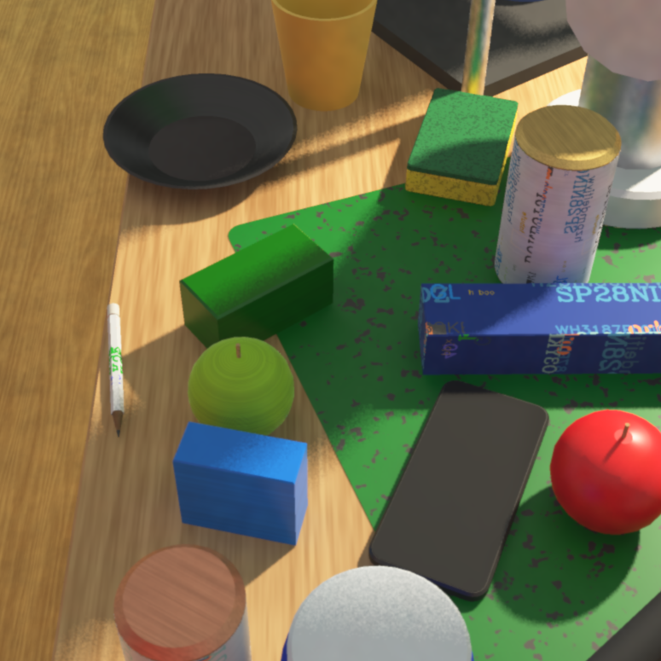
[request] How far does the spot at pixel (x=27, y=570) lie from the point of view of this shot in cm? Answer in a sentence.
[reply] The distance from the camera to the spot at pixel (x=27, y=570) is 145.5 cm.
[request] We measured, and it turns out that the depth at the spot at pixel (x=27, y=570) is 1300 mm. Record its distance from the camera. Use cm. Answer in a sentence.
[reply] The depth at the spot at pixel (x=27, y=570) is 130 cm.
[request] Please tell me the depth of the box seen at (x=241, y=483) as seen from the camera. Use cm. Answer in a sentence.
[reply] In camera coordinates, the box seen at (x=241, y=483) has a depth of 52.3 cm.
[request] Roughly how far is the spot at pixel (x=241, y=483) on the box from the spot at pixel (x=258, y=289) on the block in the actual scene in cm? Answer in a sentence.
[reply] Going straight from the spot at pixel (x=241, y=483) on the box to the spot at pixel (x=258, y=289) on the block covers 13.6 cm.
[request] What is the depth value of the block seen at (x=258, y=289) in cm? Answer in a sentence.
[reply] In camera coordinates, the block seen at (x=258, y=289) has a depth of 62.1 cm.
